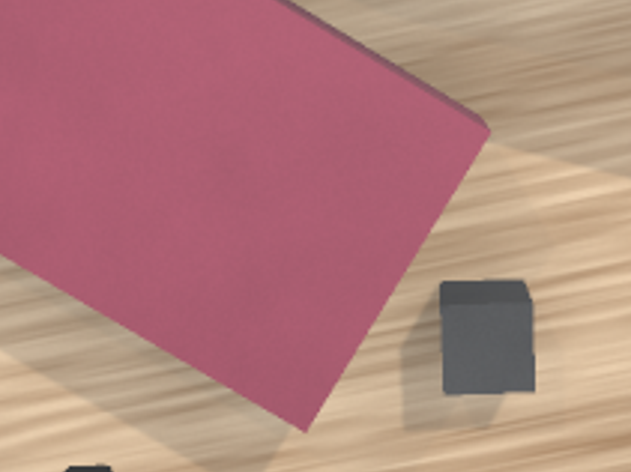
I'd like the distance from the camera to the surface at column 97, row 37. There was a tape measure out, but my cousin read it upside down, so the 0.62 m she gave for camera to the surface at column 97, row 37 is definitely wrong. 0.159 m, roughly.
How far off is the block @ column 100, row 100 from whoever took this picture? Depth: 0.161 m.
